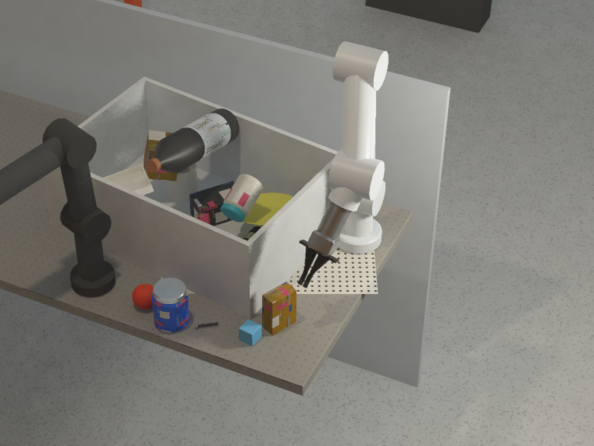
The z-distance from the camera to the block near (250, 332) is 2.8 m.
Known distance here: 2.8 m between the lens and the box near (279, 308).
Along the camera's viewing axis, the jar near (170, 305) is 2.8 m out.
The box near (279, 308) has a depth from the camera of 2.8 m.
